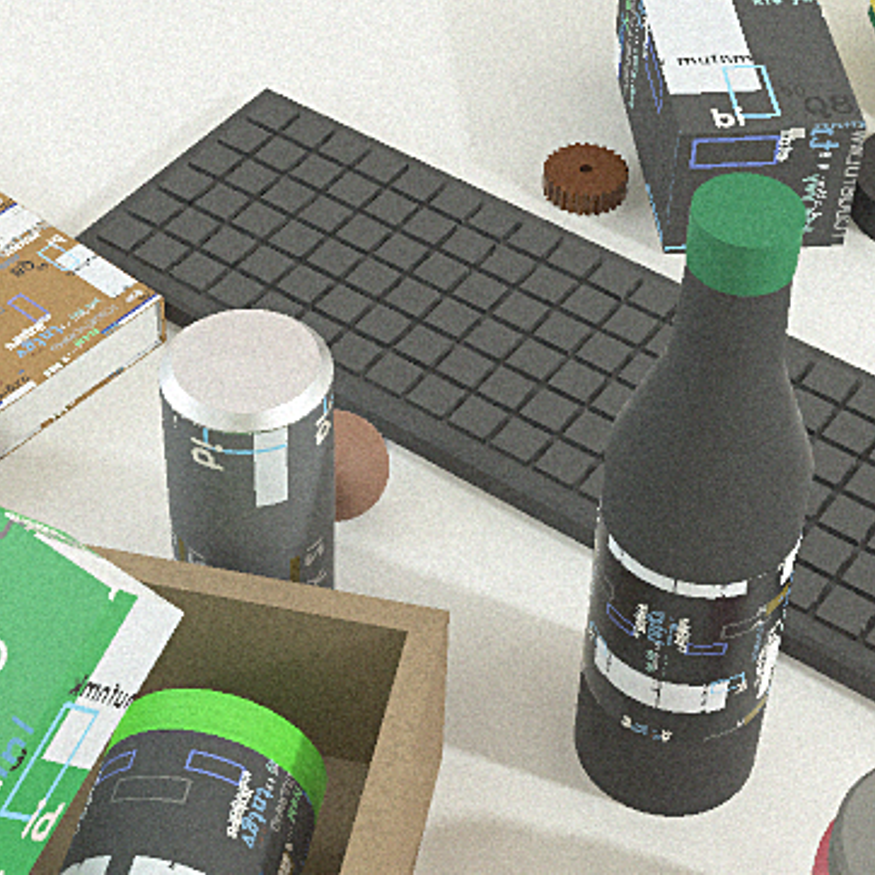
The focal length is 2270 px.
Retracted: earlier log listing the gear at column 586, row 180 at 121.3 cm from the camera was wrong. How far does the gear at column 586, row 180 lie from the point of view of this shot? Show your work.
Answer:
Physical size ≈ 3.5 cm
Edge pixels: (542, 180), (627, 180)
Size in the image = 627 - 542 = 85 px
Distance = focal length · physical size / size in the image = 2270 · 3.5 / 85 = 93.5 cm
